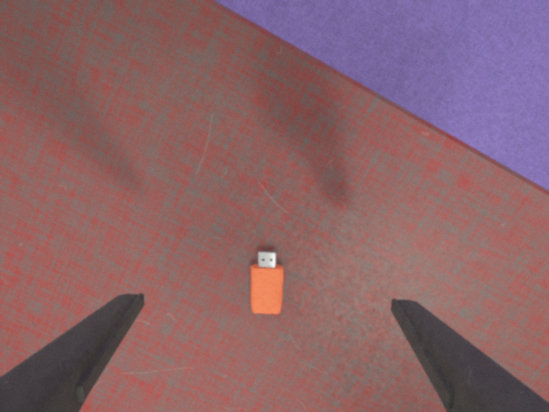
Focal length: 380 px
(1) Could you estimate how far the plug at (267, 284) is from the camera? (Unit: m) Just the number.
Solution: 0.17
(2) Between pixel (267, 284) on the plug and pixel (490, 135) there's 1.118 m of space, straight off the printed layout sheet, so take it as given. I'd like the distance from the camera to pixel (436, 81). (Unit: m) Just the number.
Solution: 1.045
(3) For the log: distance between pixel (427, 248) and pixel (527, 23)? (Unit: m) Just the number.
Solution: 1.139
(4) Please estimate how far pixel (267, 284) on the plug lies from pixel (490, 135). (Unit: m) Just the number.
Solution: 1.118
